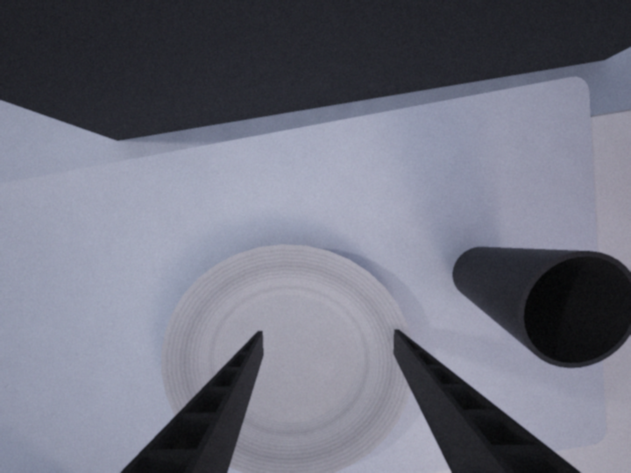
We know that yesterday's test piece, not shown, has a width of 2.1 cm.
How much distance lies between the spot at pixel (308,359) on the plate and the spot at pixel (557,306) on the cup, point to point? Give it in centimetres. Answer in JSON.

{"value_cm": 18.8}

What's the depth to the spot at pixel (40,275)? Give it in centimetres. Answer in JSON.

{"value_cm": 20.4}

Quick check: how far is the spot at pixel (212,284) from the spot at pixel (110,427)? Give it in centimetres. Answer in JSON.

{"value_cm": 17.7}

